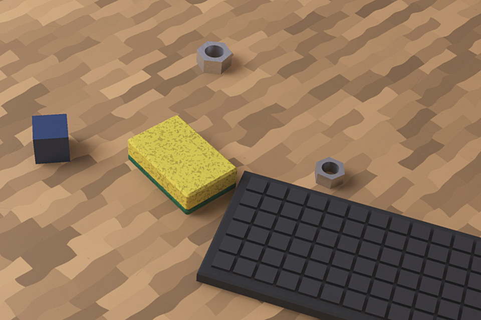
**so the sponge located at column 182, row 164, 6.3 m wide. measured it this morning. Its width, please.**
I think there's been a mix-up: it looks like 6.3cm, not 6.3 m.

